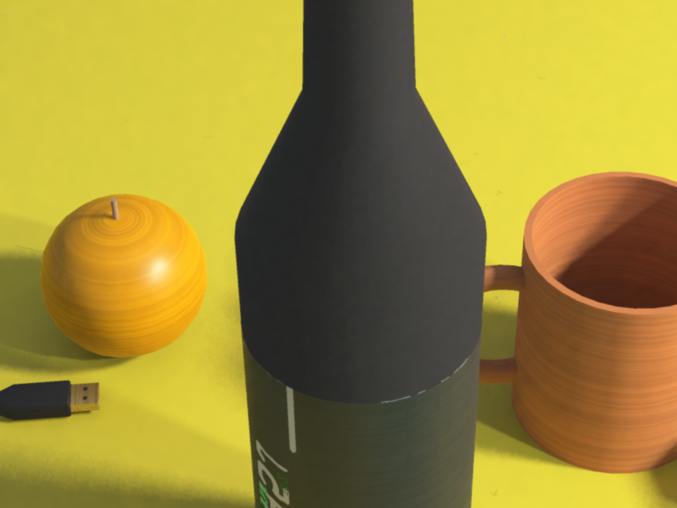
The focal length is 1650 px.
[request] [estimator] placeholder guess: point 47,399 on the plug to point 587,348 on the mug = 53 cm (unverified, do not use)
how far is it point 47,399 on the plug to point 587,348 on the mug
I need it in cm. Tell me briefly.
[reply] 22.5 cm
